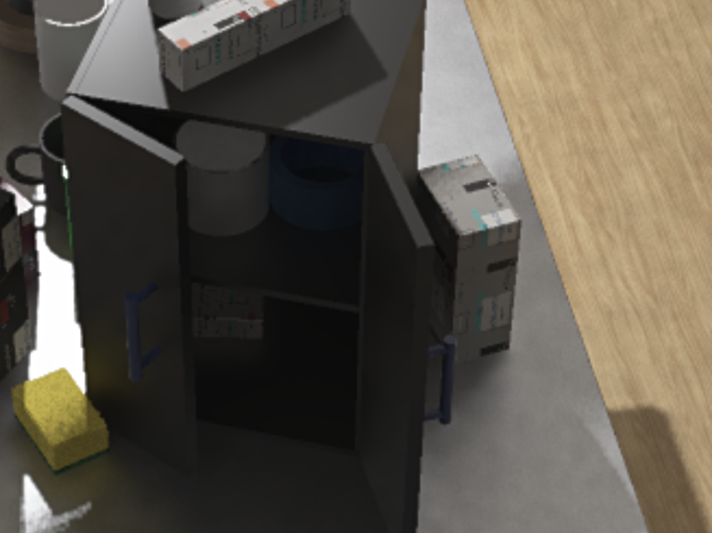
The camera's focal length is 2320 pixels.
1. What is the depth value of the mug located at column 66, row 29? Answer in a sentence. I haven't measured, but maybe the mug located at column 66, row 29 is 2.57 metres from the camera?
The range from the camera to the mug located at column 66, row 29 is 2.43 metres.
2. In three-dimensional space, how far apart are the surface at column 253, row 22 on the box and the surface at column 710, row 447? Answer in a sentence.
A straight line from the surface at column 253, row 22 on the box to the surface at column 710, row 447 would be 1.25 metres long.
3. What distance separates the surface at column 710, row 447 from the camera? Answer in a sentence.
The surface at column 710, row 447 sits 2.97 metres from the camera.
